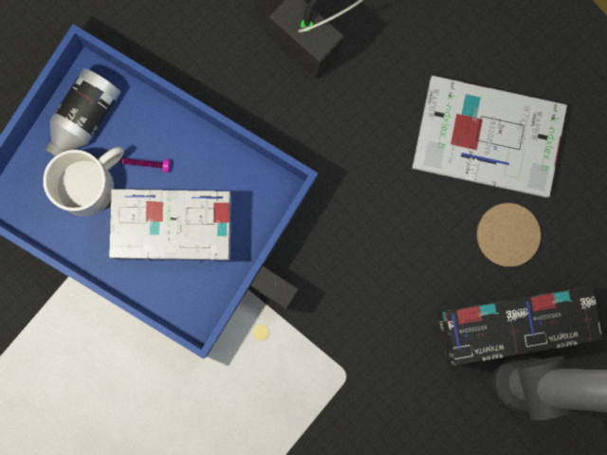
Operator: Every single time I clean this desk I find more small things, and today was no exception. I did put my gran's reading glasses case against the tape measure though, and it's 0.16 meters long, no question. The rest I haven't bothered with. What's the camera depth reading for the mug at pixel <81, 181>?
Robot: The mug at pixel <81, 181> sits 1.47 meters from the camera.
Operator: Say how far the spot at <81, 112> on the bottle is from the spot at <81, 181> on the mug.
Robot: The spot at <81, 112> on the bottle and the spot at <81, 181> on the mug are 0.11 meters apart.
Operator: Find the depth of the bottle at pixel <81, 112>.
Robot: The range from the camera to the bottle at pixel <81, 112> is 1.42 meters.
